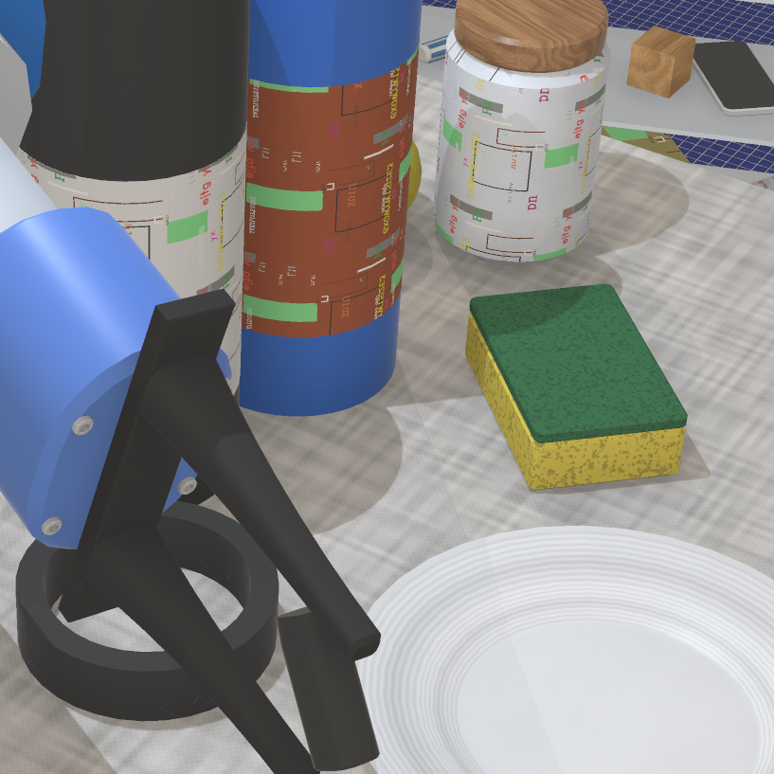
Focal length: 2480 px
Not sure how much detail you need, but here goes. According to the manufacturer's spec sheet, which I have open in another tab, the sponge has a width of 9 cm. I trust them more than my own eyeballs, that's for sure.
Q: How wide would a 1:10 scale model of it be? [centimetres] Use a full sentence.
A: That comes to 0.9 centimetres.
